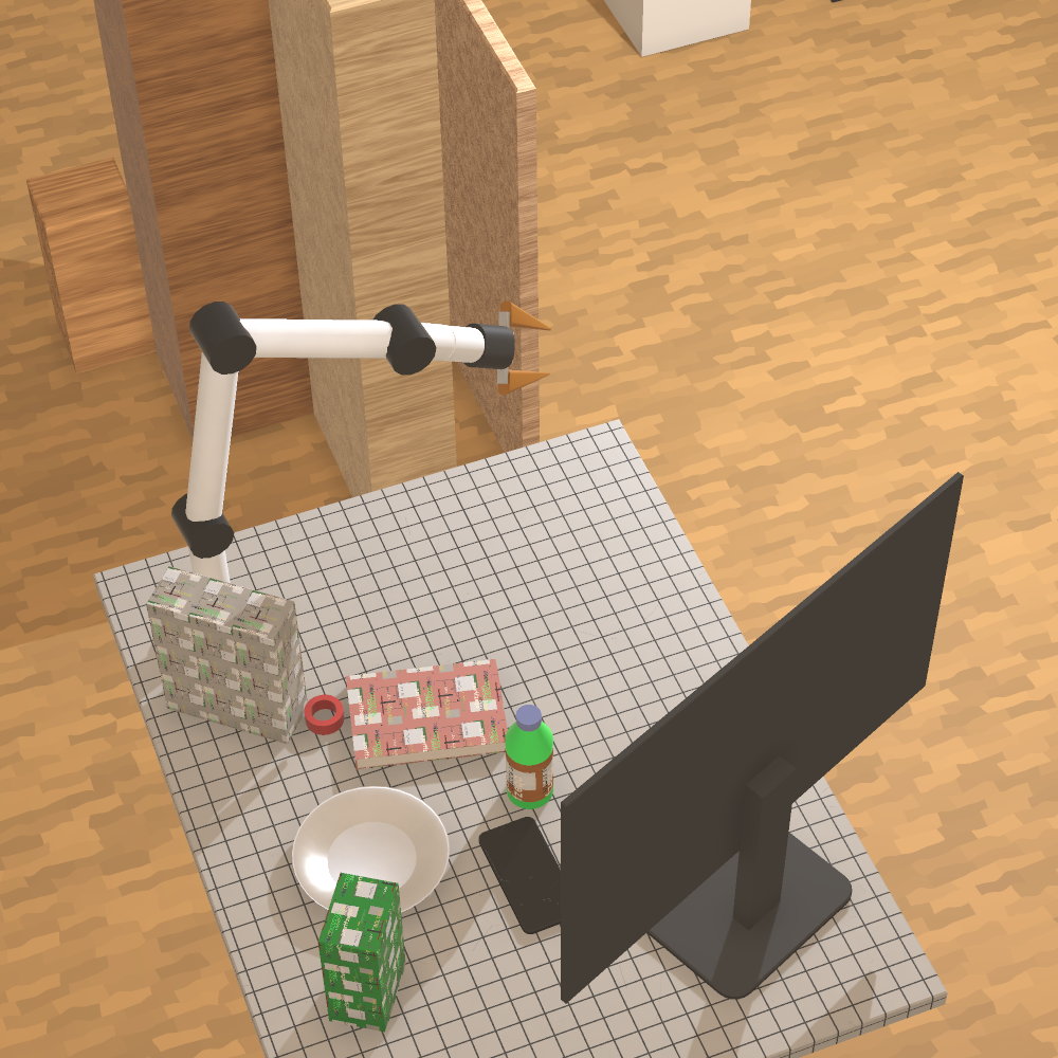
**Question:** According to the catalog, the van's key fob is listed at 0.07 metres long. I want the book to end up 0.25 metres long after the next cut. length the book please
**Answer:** ~0.19 metres.

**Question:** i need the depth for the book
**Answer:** ~3.07 metres.

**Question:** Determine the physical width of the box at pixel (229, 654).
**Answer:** ~0.19 metres.

